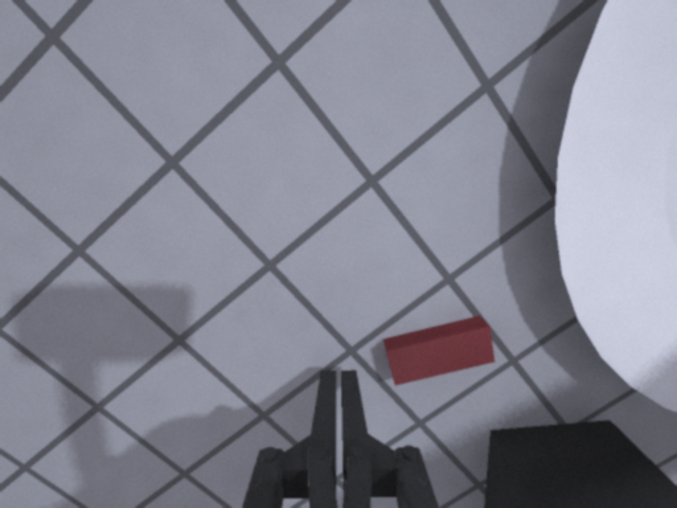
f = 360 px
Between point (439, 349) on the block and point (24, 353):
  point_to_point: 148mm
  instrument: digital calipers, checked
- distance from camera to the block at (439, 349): 127mm
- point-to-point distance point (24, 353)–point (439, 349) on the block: 148mm
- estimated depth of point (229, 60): 105mm
